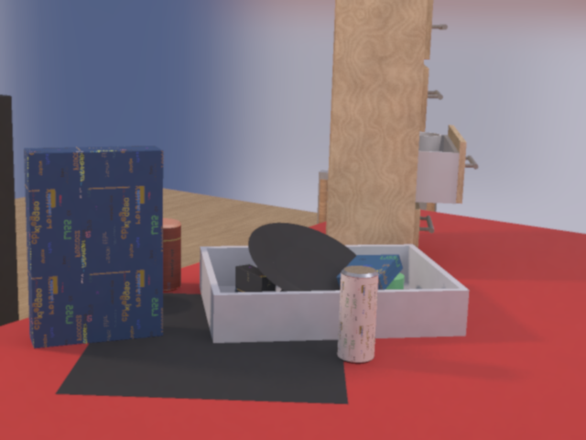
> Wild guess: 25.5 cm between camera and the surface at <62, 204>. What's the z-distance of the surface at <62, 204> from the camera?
130 cm
